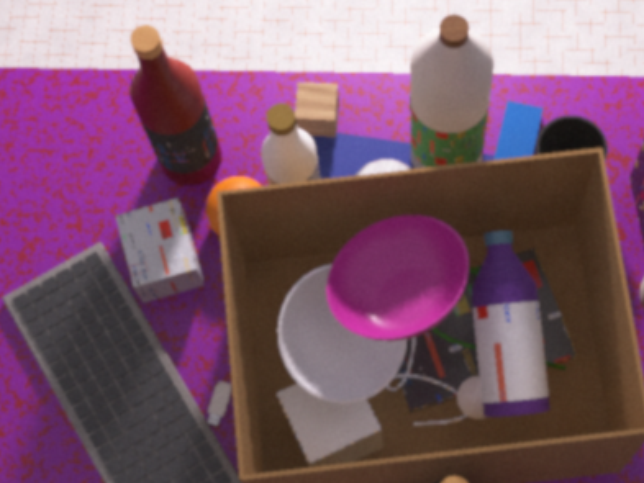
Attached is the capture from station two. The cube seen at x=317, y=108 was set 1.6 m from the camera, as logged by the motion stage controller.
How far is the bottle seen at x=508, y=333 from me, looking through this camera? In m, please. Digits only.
1.39
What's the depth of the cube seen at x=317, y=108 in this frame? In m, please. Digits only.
1.6
